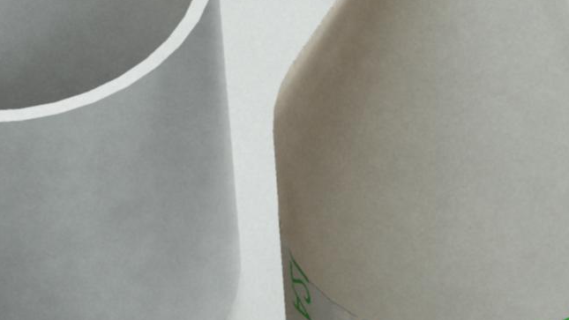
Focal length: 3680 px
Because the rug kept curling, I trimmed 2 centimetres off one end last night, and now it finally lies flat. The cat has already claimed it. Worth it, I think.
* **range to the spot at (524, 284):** 62 centimetres.
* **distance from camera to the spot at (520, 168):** 61 centimetres.
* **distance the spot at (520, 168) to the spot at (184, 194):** 16 centimetres.
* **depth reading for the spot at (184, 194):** 76 centimetres.
